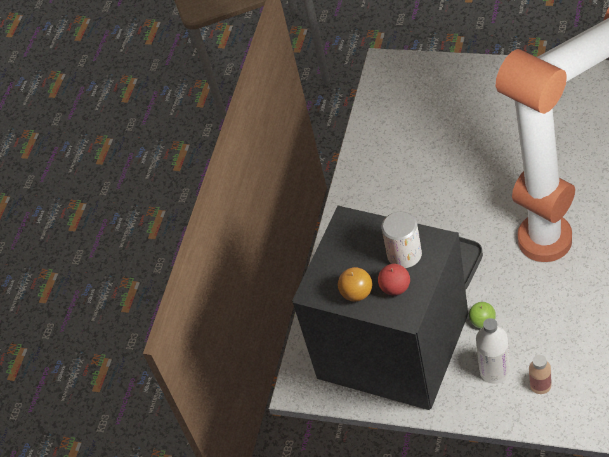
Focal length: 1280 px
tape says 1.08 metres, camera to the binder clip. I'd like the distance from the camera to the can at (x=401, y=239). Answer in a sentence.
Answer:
The camera is 2.64 metres from the can at (x=401, y=239).
